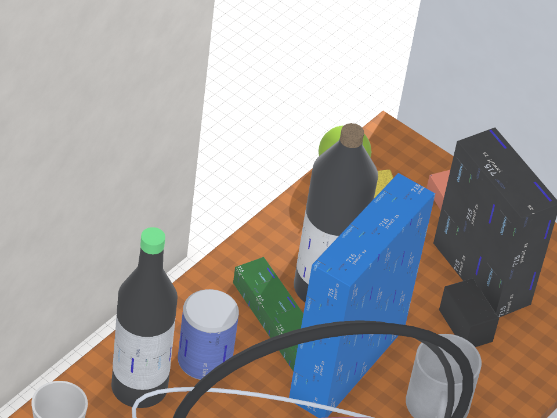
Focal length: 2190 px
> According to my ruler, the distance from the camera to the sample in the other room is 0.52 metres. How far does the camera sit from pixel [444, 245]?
3.13 metres
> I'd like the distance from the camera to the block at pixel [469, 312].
3.01 metres
